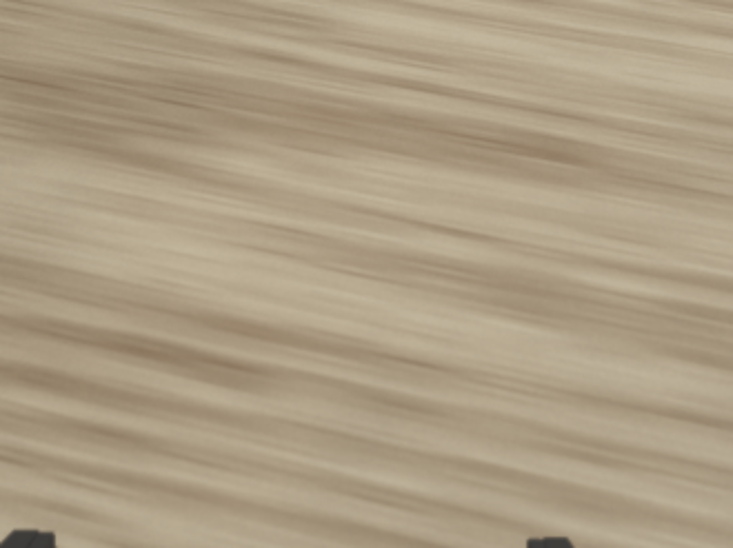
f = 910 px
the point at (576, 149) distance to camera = 0.152 m
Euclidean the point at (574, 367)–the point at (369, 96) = 0.061 m
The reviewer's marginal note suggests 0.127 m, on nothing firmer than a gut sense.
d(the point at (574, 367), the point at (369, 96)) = 0.061 m
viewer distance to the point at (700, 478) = 0.121 m
